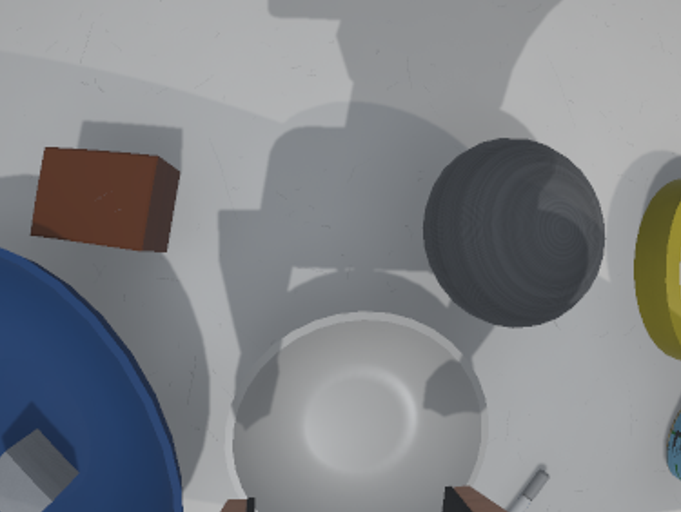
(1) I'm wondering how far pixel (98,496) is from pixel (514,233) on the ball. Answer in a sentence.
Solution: The vector from pixel (514,233) on the ball to pixel (98,496) has a length of 20.1 cm.
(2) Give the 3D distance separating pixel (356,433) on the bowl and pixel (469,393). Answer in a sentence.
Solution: The straight-line distance between pixel (356,433) on the bowl and pixel (469,393) is 5 cm.
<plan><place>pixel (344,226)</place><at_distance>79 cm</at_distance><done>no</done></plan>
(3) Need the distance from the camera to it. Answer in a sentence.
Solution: Relative to the camera, pixel (344,226) sits at a depth of 19 cm.
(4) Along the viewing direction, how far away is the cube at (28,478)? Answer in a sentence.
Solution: Measured from the camera, the cube at (28,478) is 14.3 cm away.
